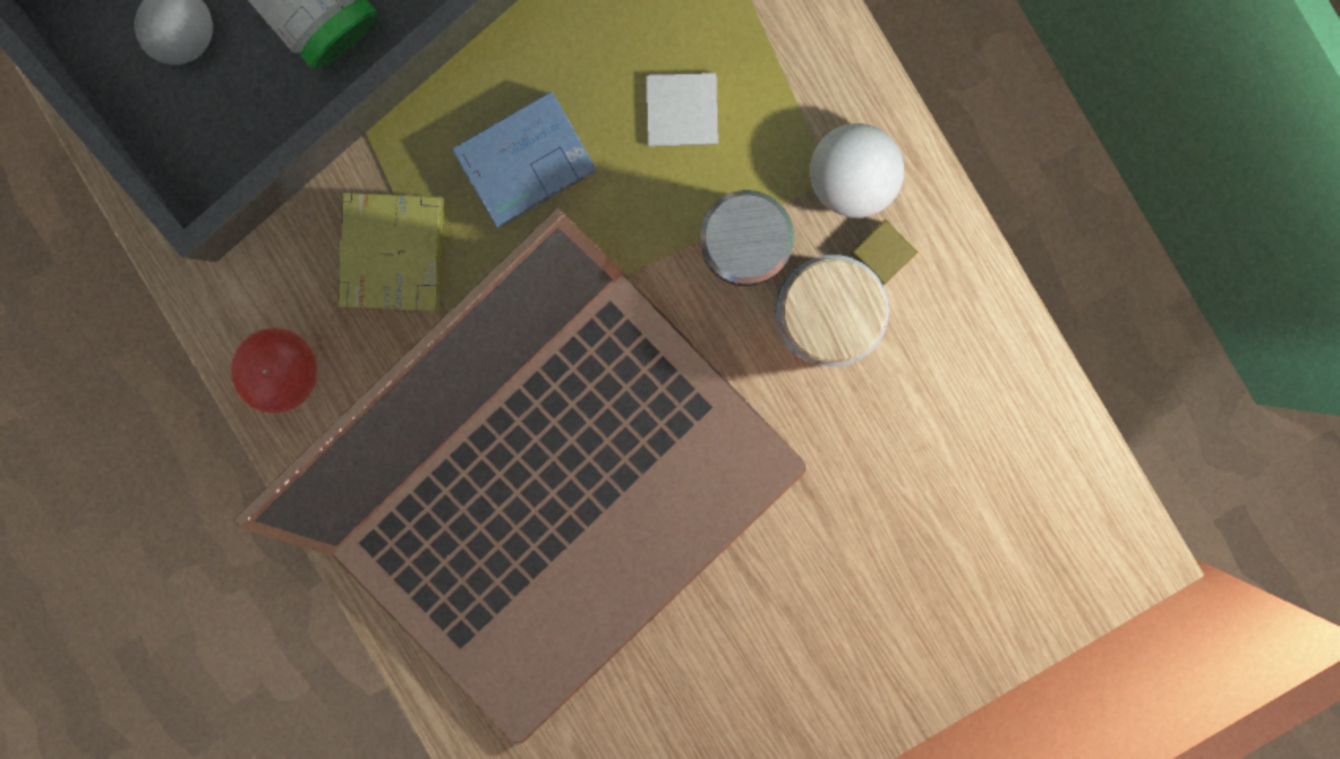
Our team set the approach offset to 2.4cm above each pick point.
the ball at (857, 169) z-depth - 175cm
